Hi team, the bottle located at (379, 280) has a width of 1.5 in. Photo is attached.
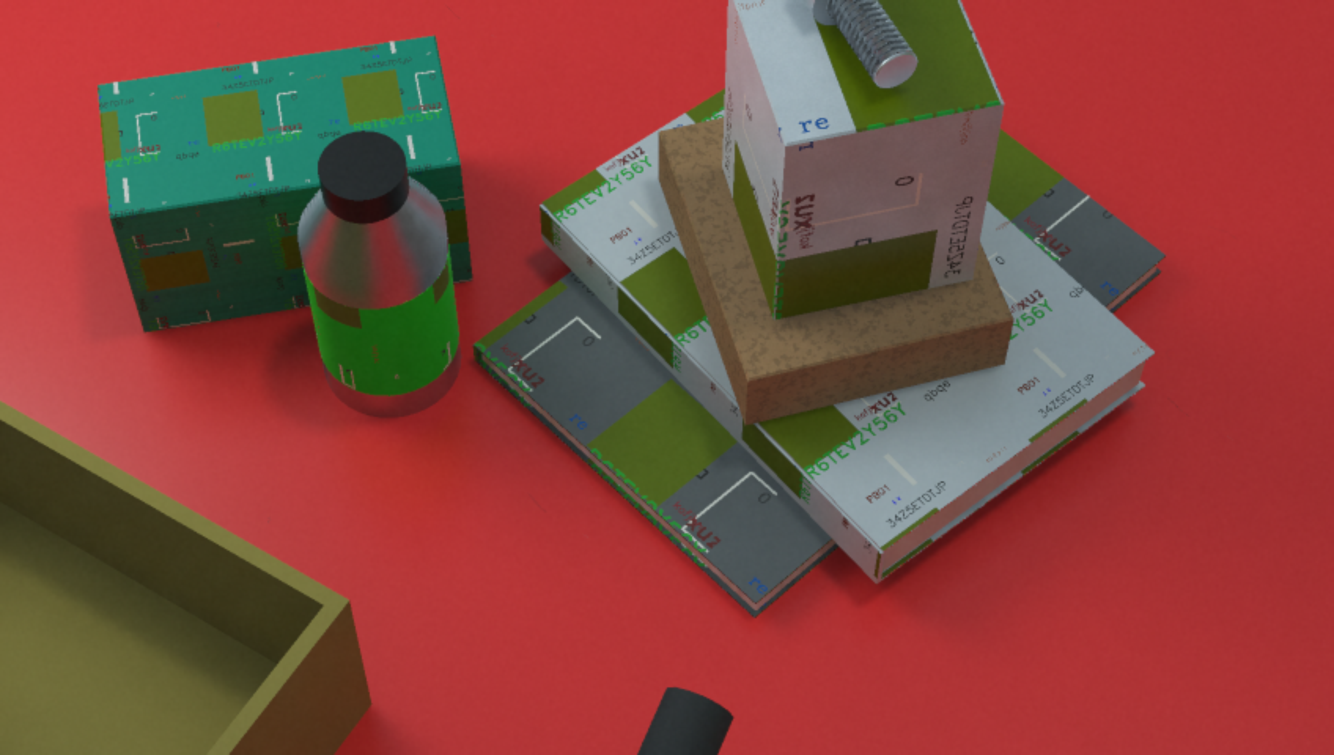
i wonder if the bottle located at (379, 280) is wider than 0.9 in yes
